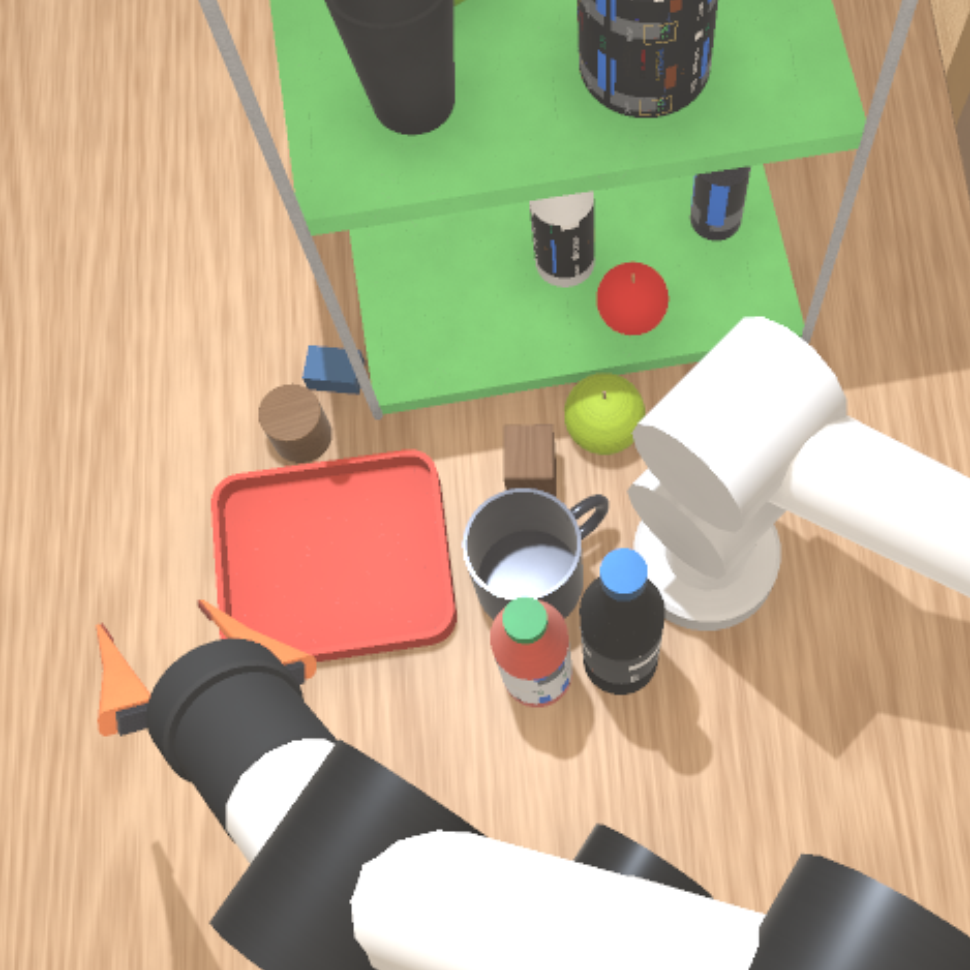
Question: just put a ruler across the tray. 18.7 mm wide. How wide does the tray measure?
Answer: About 18.7 cm, going by the photo. Is 18.7 mm a typo?

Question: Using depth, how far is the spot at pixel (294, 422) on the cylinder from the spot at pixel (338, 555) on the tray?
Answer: 11.2 cm

